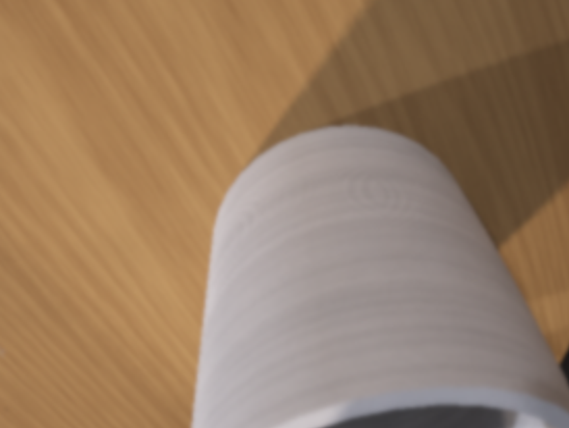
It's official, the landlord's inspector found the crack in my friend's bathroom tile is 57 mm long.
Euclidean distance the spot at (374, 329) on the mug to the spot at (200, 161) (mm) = 77
